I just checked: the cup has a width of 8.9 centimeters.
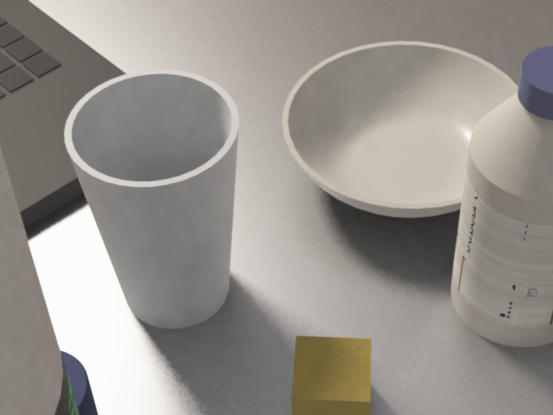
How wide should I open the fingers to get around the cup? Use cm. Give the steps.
True size = 8.9 cm, as given
So the width is 8.9 cm.
